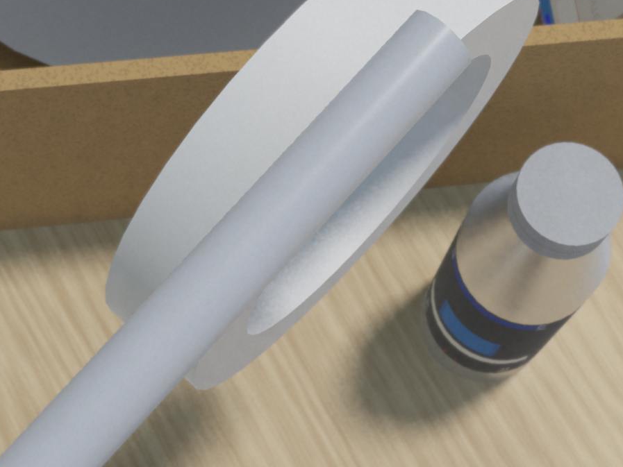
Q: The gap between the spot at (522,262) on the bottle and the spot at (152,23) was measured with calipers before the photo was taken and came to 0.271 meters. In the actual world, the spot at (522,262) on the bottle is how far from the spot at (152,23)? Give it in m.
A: Going straight from the spot at (522,262) on the bottle to the spot at (152,23) covers 0.271 meters.
